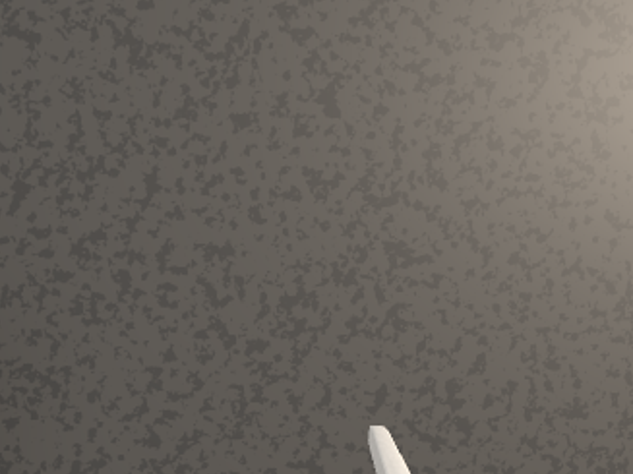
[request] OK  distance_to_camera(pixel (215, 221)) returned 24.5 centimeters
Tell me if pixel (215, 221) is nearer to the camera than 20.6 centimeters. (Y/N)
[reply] N
